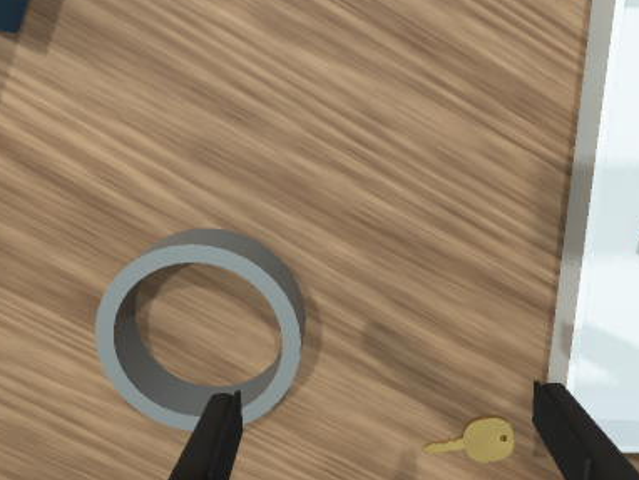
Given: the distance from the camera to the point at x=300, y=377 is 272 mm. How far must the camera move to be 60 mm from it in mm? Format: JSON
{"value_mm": 212}
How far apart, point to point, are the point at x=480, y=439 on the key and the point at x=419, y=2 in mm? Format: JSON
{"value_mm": 208}
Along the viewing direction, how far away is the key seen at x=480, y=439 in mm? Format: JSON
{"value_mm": 273}
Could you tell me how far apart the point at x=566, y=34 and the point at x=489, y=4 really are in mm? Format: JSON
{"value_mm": 35}
